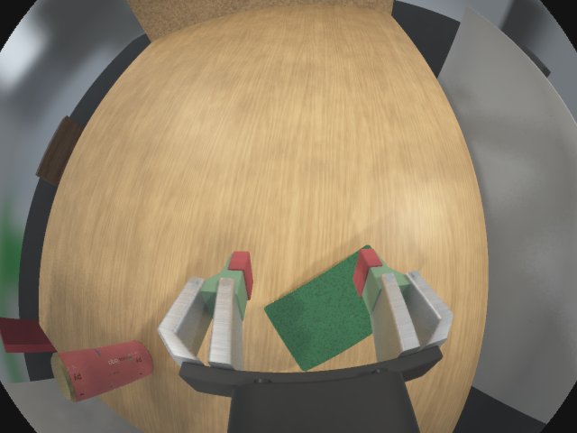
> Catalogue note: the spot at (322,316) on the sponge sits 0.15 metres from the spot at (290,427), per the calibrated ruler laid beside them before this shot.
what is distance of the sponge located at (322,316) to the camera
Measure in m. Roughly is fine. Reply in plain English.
The sponge located at (322,316) has a depth from the camera of 0.18 metres.
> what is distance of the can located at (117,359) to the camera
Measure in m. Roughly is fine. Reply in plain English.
The distance from the camera to the can located at (117,359) is 0.15 metres.
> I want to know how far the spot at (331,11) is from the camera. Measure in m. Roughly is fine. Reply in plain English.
The z-distance from the camera to the spot at (331,11) is 0.46 metres.
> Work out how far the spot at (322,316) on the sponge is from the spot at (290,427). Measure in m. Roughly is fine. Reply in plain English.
As the crow flies, the spot at (322,316) on the sponge to the spot at (290,427) is 0.15 metres.
